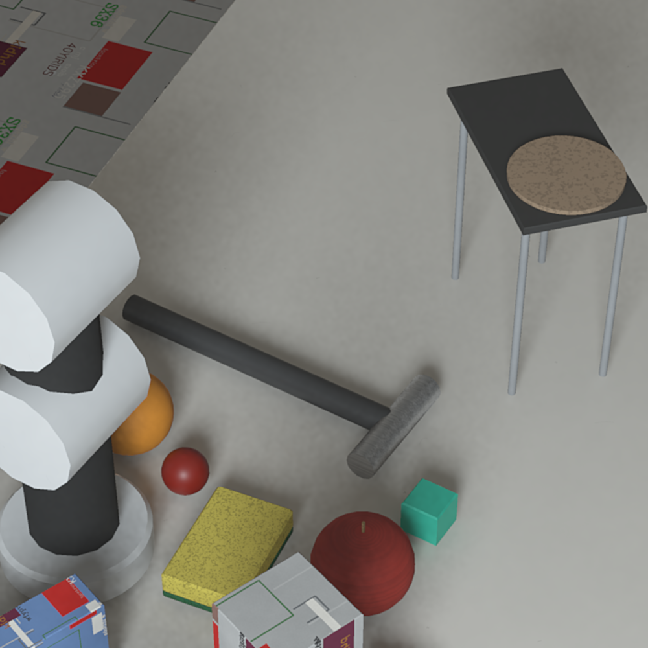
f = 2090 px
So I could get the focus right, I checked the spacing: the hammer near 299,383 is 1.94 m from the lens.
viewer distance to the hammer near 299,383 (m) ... 1.94
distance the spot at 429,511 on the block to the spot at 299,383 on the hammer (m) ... 0.2
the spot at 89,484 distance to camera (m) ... 1.72
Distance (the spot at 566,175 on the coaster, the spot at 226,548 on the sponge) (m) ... 0.44
